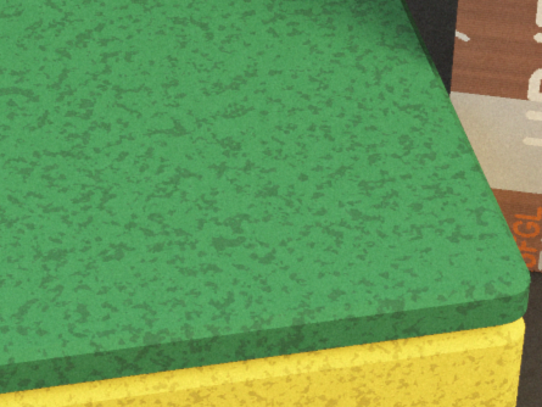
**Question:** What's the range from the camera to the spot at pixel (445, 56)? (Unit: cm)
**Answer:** Roughly 35.3 centimeters.

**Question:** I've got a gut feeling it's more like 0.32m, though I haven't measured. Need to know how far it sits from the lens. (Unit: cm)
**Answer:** 35.3 centimeters from the camera.

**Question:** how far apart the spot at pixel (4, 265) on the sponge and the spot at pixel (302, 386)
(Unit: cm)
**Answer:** They're about 3.4 centimeters apart.

